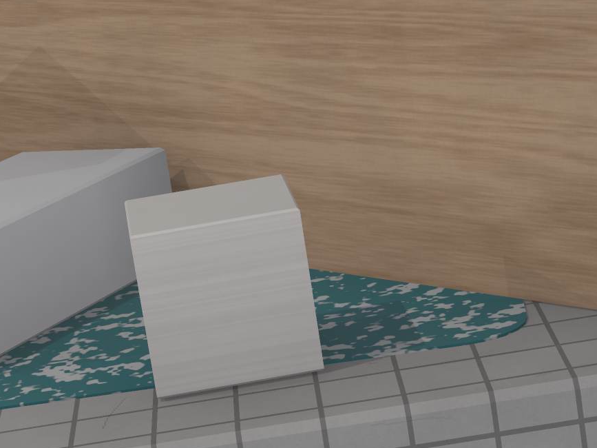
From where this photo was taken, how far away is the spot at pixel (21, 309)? Approximately 613 mm.
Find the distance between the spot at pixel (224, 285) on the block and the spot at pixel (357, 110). I'd say 84 mm.
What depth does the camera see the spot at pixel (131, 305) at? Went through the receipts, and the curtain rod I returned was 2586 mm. It's roughly 635 mm from the lens.
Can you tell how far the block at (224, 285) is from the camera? Close to 547 mm.
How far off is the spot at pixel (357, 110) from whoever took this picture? Somewhere near 613 mm.
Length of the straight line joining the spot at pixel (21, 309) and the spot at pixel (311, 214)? I get 80 mm.
